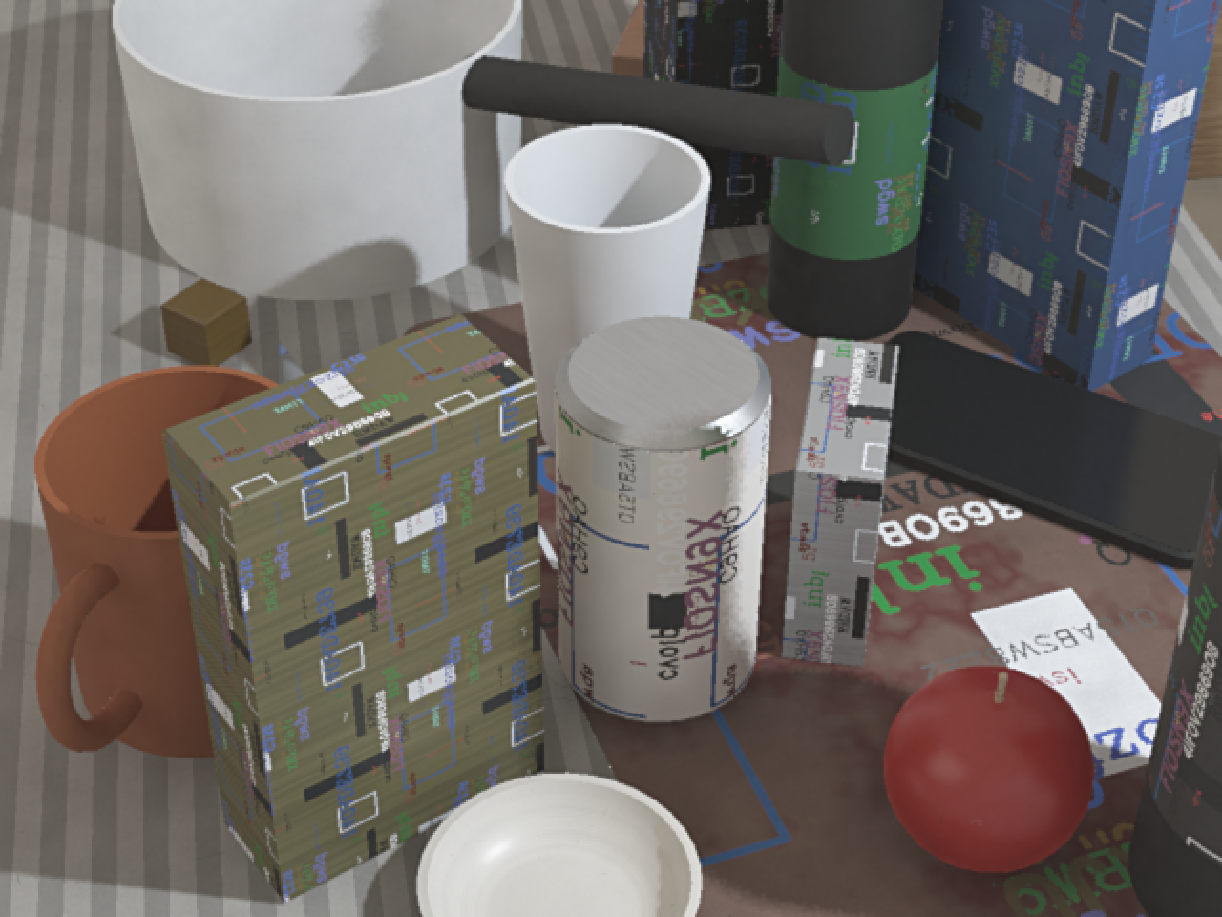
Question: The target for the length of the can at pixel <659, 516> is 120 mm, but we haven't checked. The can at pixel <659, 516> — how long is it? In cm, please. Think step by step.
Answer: Distance ≈ 69.2 cm
Opposite edges: (662, 318), (662, 723)
Span in the image = 723 - 318 = 405 px
Focal length ≈ 2170 px
True span = distance · span in the image / focal length = 69.2 · 405 / 2170 = 12.9 cm
